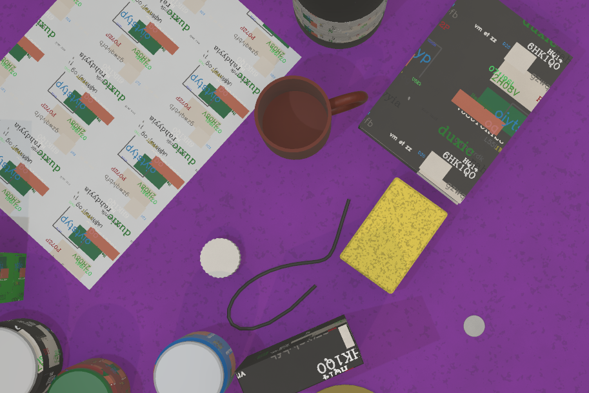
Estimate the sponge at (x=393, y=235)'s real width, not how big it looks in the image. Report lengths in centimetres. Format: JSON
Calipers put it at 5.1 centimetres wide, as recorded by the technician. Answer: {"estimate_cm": 5.1}
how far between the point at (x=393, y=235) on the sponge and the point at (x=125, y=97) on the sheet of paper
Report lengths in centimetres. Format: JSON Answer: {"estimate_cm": 24.8}
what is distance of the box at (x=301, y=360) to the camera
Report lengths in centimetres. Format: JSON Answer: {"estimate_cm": 100.8}
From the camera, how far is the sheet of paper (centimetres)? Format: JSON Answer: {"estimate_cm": 118}
